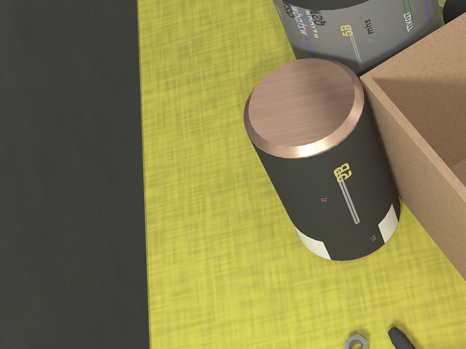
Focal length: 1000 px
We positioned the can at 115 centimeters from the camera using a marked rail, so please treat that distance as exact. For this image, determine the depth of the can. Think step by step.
Distance ≈ 115.0 cm, as given
No estimate is needed, so the answer is 115.0 cm.
